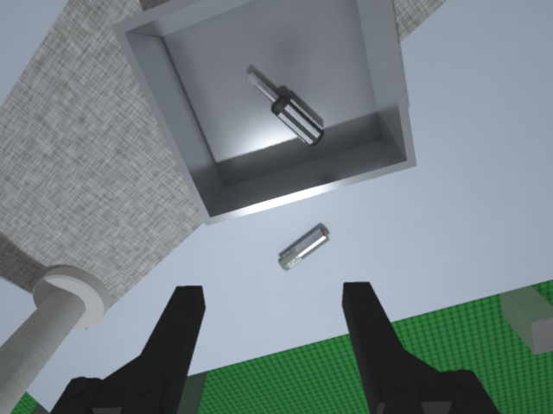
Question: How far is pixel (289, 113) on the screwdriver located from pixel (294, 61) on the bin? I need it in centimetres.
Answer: Roughly 4.8 cm.

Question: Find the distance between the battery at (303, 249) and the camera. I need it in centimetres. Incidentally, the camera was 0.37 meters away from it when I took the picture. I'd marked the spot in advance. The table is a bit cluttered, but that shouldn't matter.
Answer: 37 cm.

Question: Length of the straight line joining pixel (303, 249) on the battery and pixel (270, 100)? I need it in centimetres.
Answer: Roughly 16.8 cm.

